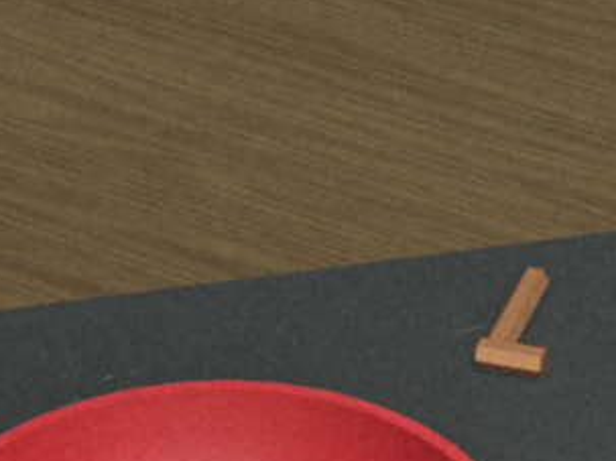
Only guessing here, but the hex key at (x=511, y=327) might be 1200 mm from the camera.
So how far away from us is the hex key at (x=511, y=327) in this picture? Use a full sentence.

In camera coordinates, the hex key at (x=511, y=327) has a depth of 756 mm.

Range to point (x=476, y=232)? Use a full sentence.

The depth of point (x=476, y=232) is 3089 mm.

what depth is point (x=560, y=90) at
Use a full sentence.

The range from the camera to point (x=560, y=90) is 3329 mm.

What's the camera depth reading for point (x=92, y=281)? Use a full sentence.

In camera coordinates, point (x=92, y=281) has a depth of 3033 mm.

